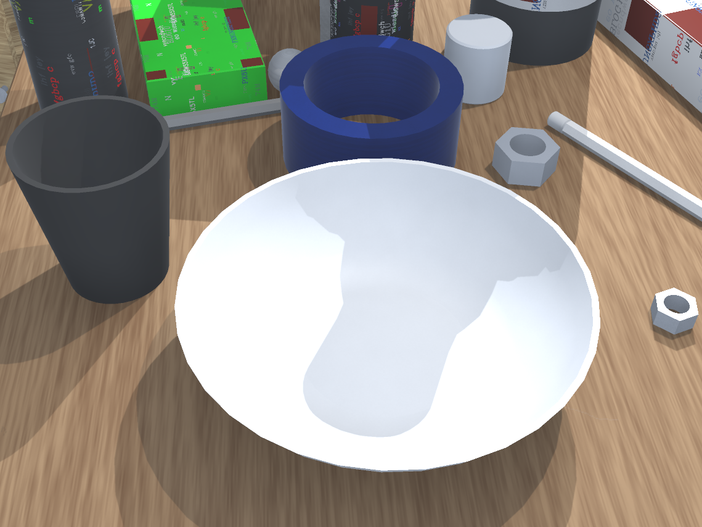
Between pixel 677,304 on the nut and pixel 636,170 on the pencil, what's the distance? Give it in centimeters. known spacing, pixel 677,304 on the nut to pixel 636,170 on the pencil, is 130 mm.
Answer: It's 13 cm.
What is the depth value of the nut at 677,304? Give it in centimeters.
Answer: It's 57.4 cm away.
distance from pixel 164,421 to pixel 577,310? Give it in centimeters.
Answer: It comes to 24.3 cm.
